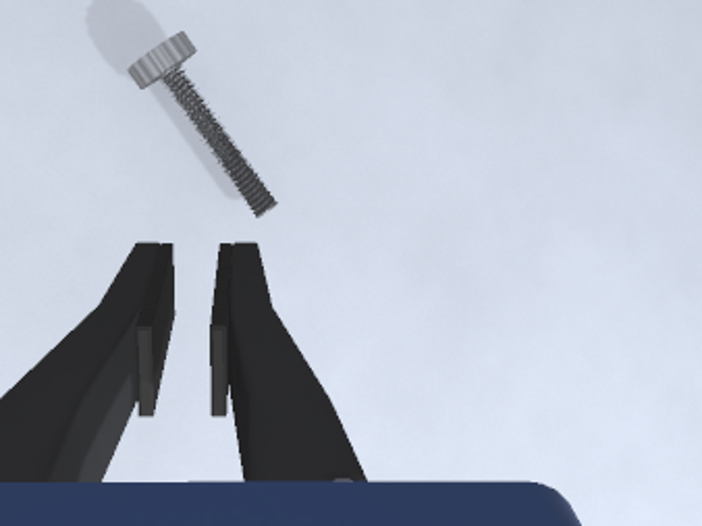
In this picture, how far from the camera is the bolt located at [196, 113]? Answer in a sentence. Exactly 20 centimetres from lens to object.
The bolt located at [196, 113] is at a depth of 20 centimetres.
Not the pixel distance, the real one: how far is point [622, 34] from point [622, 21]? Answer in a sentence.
The segment joining point [622, 34] and point [622, 21] has a length of 0.4 centimetres.
